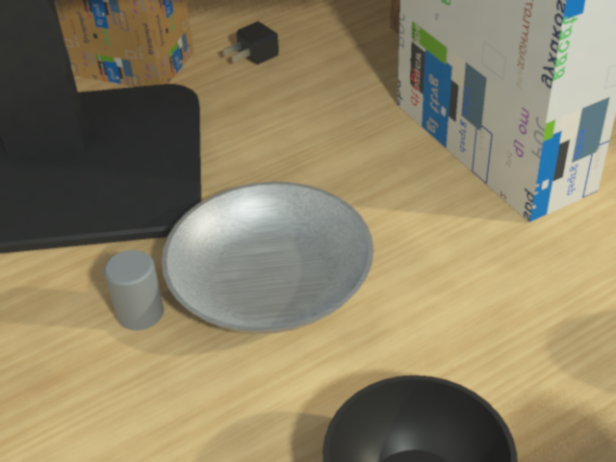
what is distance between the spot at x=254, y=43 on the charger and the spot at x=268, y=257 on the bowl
~228 millimeters.
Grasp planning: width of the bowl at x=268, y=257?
~127 millimeters.
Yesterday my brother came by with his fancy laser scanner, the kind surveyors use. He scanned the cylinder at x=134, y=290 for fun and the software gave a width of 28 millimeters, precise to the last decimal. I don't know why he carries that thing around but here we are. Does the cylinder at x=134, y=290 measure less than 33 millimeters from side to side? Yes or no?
Yes.
